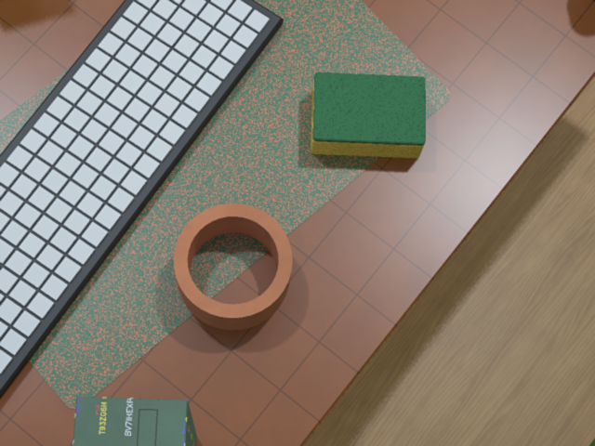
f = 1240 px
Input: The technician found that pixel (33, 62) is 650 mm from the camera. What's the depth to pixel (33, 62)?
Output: 650 mm
